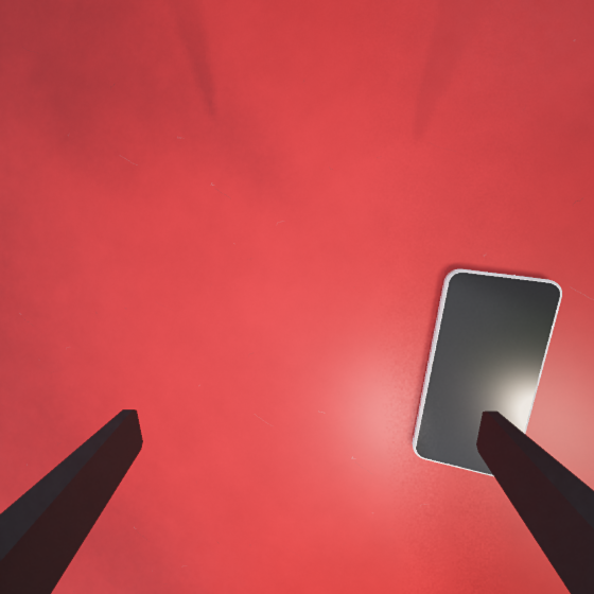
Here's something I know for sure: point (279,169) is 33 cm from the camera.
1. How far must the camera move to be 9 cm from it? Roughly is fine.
That comes to 24 cm.
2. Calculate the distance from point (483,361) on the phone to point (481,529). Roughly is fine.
19 cm
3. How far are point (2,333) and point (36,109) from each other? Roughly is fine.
I get 32 cm.
